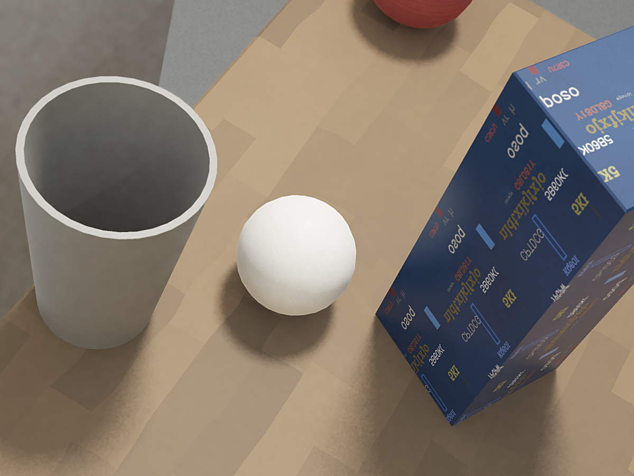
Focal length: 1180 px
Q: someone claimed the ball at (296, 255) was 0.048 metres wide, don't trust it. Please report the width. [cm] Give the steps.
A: Depth ≈ 54.5 cm
Opposite edges: (236, 255), (355, 255)
Size in the image = 355 − 236 = 119 px
Real size = depth × size in the image / focal length = 54.5 × 119 / 1180 = 5.5 cm
